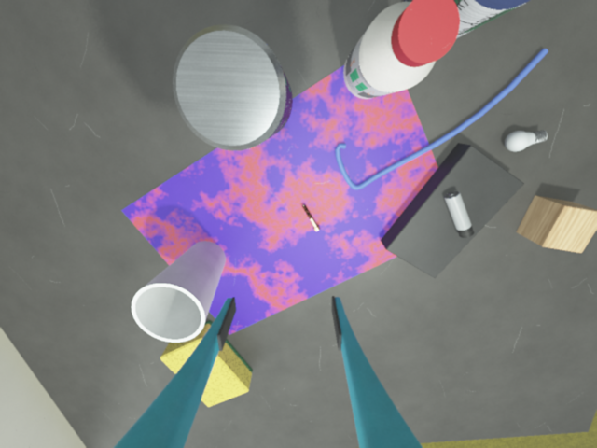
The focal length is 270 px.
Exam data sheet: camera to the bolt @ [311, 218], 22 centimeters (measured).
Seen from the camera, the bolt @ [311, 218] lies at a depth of 22 centimeters.
